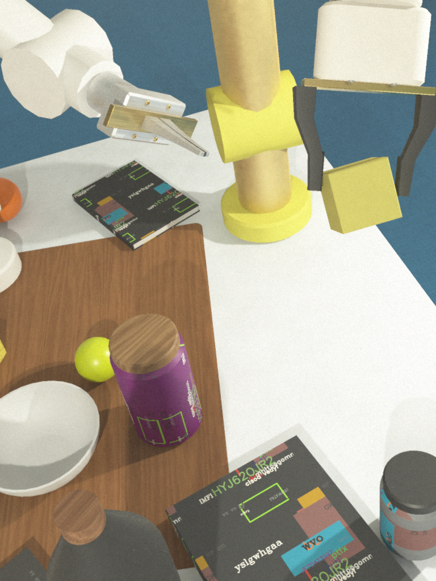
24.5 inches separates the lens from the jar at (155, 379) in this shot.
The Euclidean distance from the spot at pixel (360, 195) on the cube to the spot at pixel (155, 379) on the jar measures 9.7 inches.
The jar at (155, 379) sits 24.5 inches from the camera.
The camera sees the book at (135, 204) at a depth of 37.3 inches.
